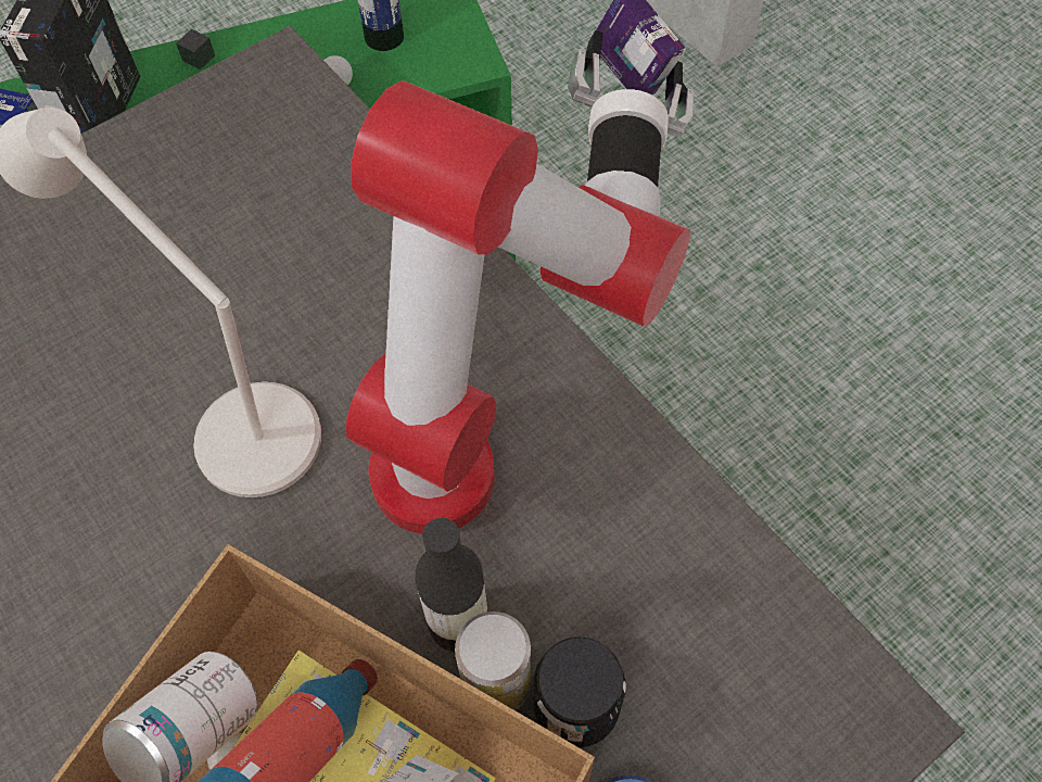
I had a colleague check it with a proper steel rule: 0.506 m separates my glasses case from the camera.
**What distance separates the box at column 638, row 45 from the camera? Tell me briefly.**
1.13 m, roughly.

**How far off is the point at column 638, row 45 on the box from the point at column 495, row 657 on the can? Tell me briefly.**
~0.632 m

